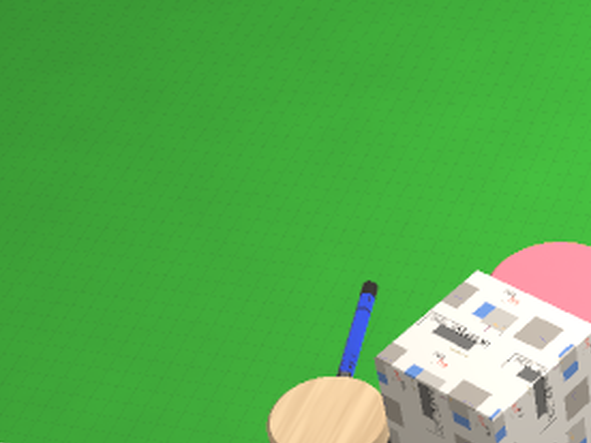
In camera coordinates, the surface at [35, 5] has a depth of 63 inches.
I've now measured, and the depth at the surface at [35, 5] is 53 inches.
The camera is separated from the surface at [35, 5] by 53 inches.
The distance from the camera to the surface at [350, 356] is 39.6 inches.
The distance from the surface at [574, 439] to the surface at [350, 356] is 9.7 inches.
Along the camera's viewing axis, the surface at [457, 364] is 29.6 inches out.
